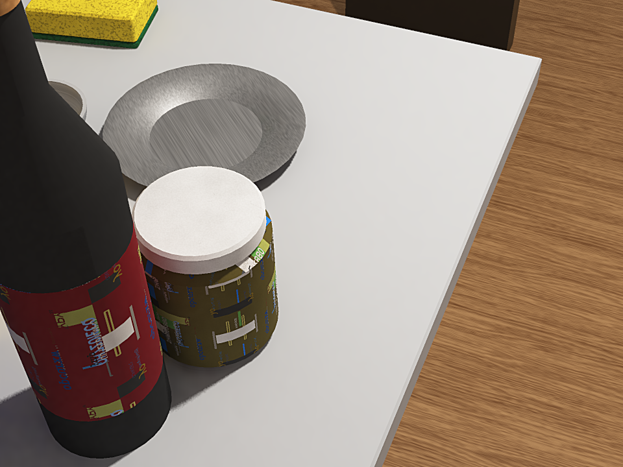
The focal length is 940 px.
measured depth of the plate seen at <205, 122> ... 75.2 cm
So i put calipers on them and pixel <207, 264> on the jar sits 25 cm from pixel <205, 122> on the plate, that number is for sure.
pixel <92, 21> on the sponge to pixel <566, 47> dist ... 141.6 cm
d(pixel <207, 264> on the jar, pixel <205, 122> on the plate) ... 25 cm
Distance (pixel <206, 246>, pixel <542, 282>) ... 112.4 cm
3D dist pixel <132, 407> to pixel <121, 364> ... 4 cm
